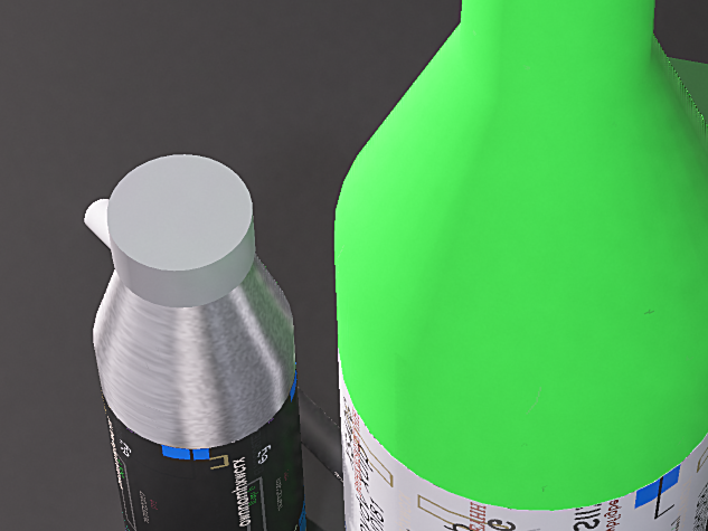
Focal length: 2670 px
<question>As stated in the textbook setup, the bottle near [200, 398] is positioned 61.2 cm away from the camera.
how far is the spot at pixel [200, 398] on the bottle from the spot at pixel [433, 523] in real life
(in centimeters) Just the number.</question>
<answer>8.5</answer>
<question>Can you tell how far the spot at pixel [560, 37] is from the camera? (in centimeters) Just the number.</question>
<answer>45.4</answer>
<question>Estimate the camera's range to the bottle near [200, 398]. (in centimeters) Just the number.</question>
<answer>61.2</answer>
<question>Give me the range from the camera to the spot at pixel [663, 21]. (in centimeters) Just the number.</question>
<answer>82.1</answer>
